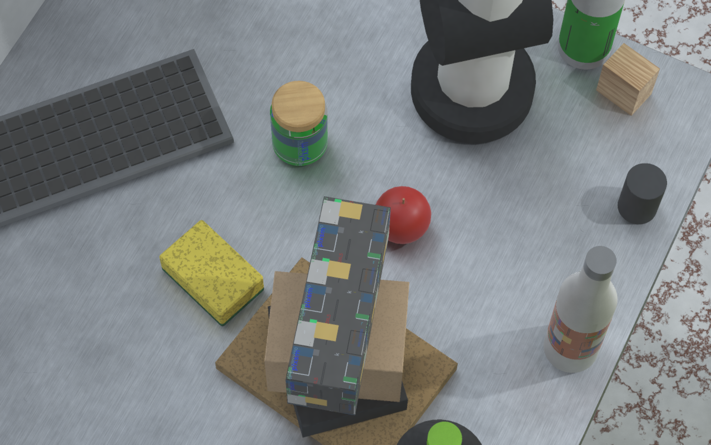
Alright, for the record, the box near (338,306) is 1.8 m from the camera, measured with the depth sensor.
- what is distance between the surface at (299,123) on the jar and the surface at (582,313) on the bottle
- It comes to 0.4 m.
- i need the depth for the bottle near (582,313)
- That's 1.9 m.
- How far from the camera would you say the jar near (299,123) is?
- 2 m from the camera.
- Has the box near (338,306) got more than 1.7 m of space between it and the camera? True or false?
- true
